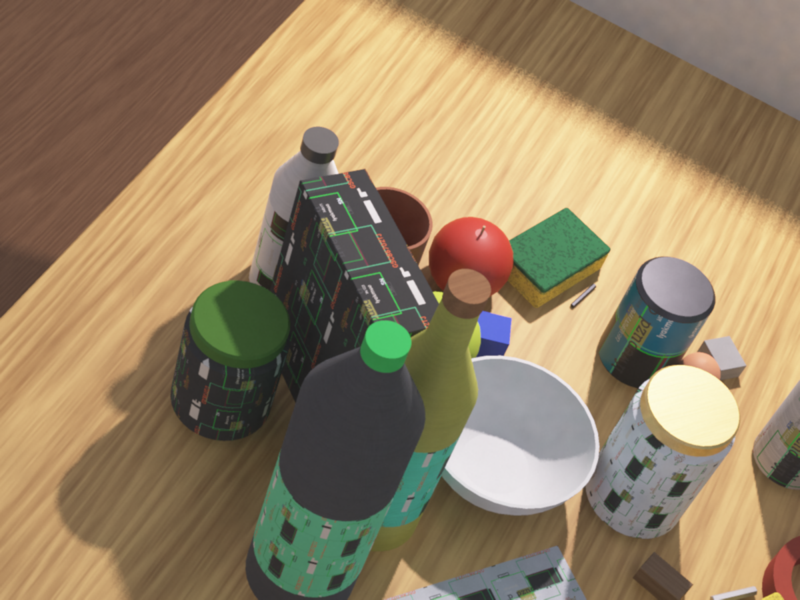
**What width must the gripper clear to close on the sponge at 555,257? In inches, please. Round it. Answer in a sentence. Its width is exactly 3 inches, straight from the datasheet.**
It's 3 inches.

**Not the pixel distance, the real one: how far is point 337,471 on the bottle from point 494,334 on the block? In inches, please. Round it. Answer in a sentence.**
I get 17 inches.

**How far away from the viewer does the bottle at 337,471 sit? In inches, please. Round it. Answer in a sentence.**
That's 46 inches.

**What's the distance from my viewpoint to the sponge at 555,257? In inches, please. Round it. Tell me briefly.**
64 inches from the camera.

